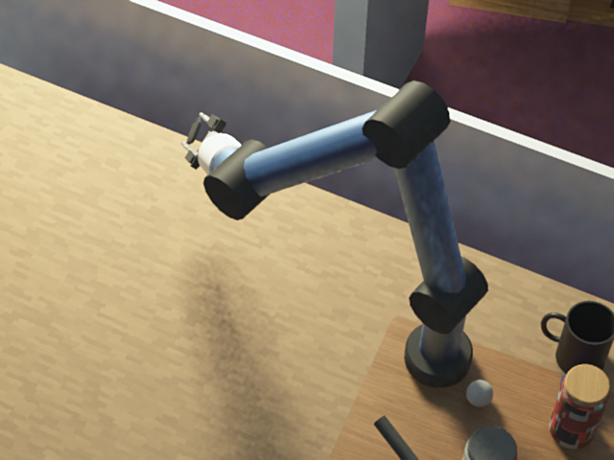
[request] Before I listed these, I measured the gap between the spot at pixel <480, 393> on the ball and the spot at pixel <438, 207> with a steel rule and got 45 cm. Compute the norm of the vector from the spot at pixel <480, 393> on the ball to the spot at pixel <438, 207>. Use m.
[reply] 0.45 m
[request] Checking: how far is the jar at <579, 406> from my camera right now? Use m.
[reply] 2.55 m
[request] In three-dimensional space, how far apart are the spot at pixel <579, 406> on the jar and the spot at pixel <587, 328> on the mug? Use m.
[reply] 0.27 m
